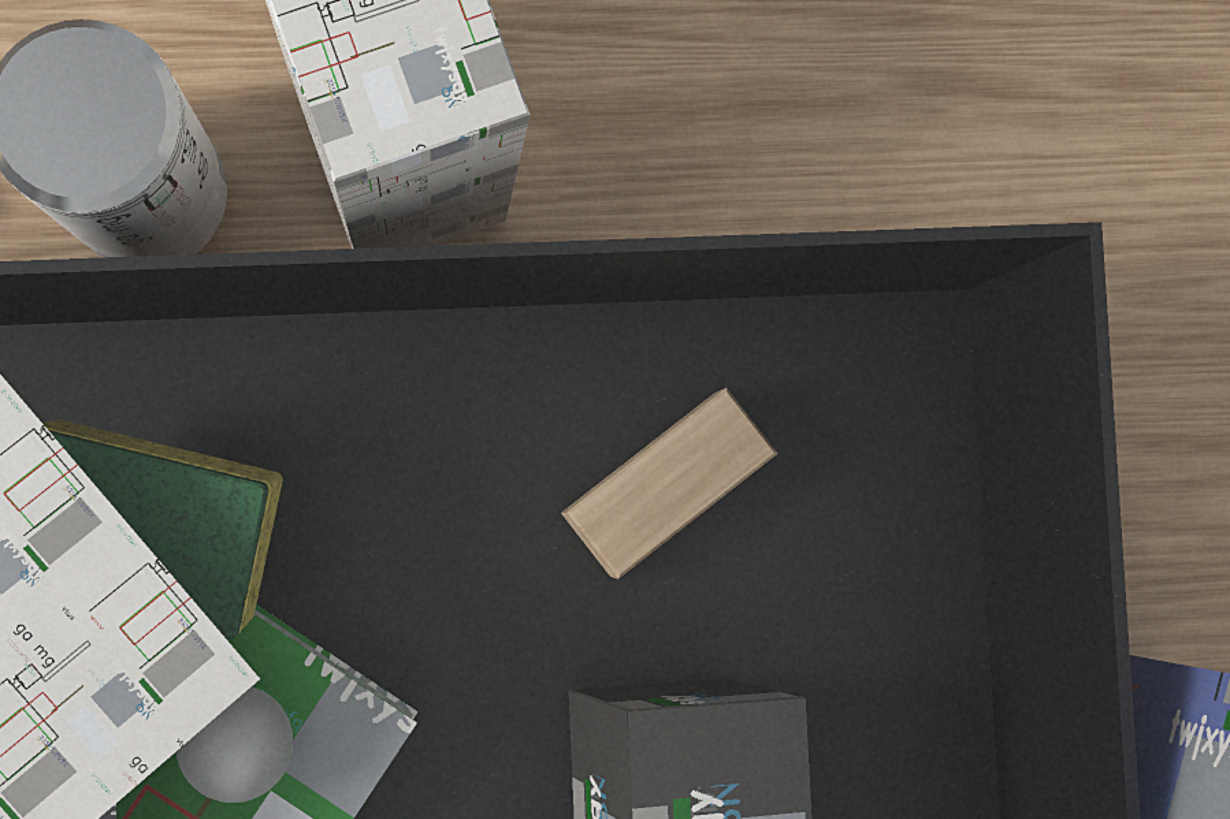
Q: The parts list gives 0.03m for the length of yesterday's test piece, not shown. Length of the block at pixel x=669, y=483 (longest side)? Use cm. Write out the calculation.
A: Depth ≈ 58.9 cm
Endpoints: (588, 546), (750, 420)
Apparent size = sqrt((750 - 588)^2 + (546 - 420)^2) = 205 px
Focal length ≈ 1490 px
Actual size = depth * apparent size / focal length = 58.9 * 205 / 1490 = 8.1 cm
